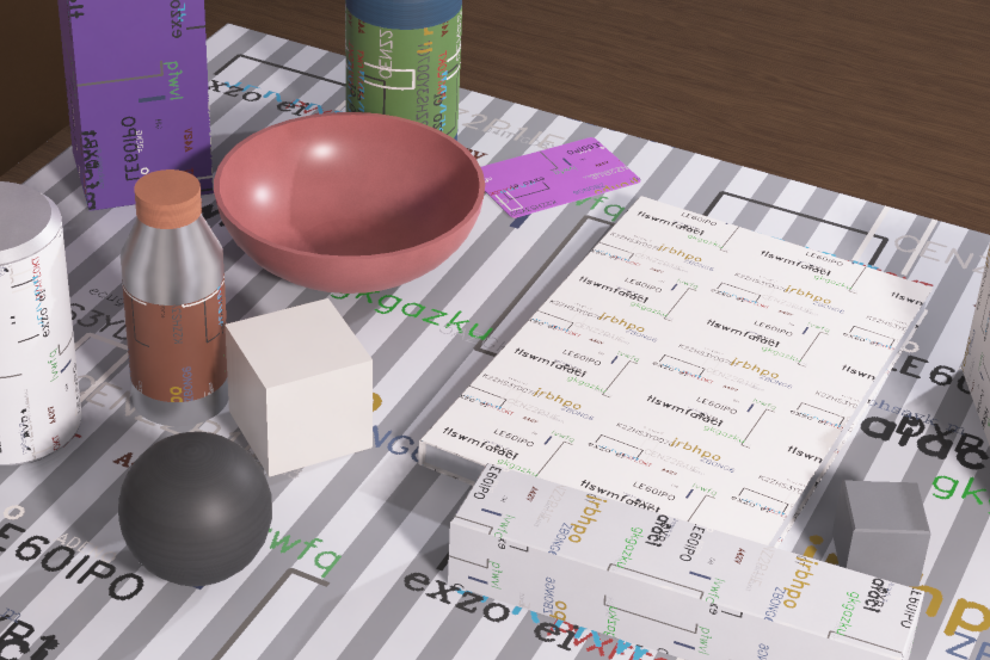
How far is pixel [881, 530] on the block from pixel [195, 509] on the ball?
11.6 inches.
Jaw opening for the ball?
2.5 inches.
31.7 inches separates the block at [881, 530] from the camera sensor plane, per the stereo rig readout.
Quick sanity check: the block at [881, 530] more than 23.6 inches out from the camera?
Yes.
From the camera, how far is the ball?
30.7 inches.
